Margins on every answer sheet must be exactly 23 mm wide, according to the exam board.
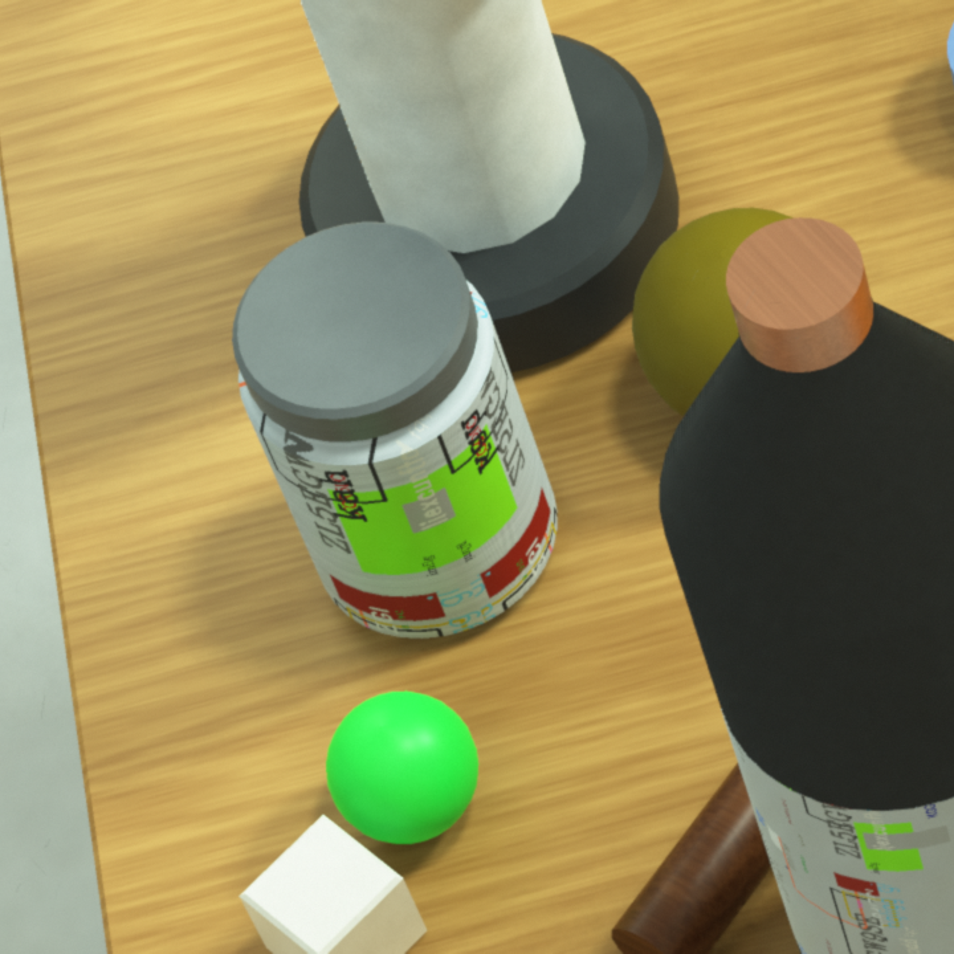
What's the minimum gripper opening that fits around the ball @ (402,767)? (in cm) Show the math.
Distance ≈ 124.5 cm
Edges: (326, 767), (477, 767)
Span in the image = 477 − 326 = 151 px
Focal length ≈ 4470 px
Physical span = distance × span in the image / focal length = 124.5 × 151 / 4470 = 4.2 cm
